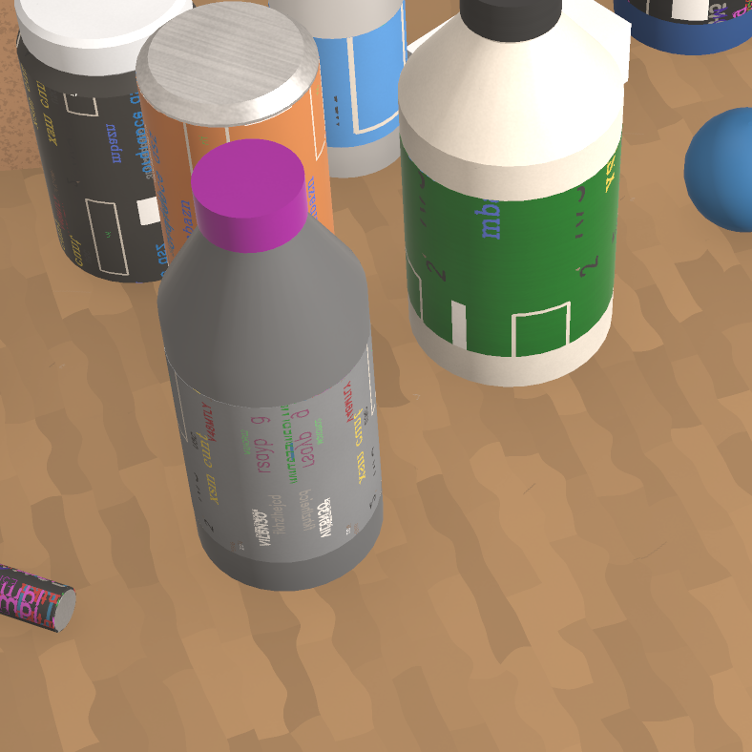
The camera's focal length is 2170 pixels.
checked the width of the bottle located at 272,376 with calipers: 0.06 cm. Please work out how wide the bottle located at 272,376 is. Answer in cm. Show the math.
0.06 cm can't be right, so I'll go by the picture.
Depth ≈ 60.7 cm
Edge pixels: (170, 381), (372, 348)
Apparent size = √((372 - 170)² + (381 - 348)²) = 205 px
Physical size = depth · apparent size / focal length = 60.7 · 205 / 2170 = 5.7 cm
